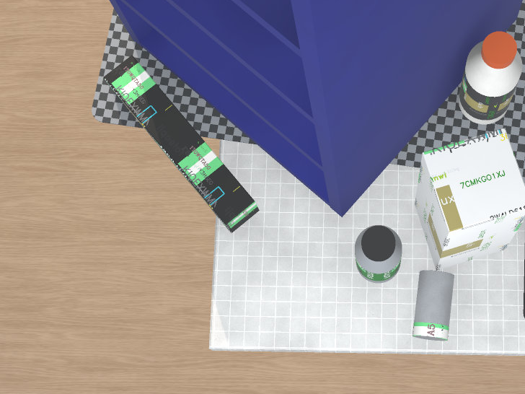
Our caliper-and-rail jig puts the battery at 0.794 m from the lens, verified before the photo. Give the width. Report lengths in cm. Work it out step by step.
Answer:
Depth ≈ 79.4 cm (as stated)
Edge pixels: (416, 303), (451, 307)
Size in pixels = √((451 - 416)² + (307 - 303)²) = 35 px
Focal length ≈ 1150 px
Actual size = depth × size in pixels / focal length = 79.4 × 35 / 1150 = 2.4 cm
